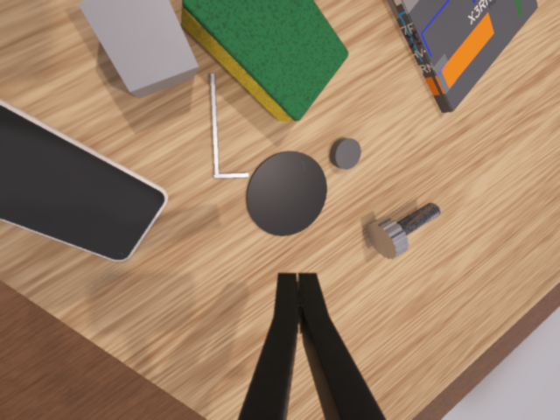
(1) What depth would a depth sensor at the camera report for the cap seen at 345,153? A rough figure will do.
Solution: 25 centimetres
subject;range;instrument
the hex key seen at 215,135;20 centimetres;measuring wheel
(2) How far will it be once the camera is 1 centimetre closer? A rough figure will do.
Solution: 19 centimetres
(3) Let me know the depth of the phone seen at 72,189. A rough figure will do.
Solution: 17 centimetres
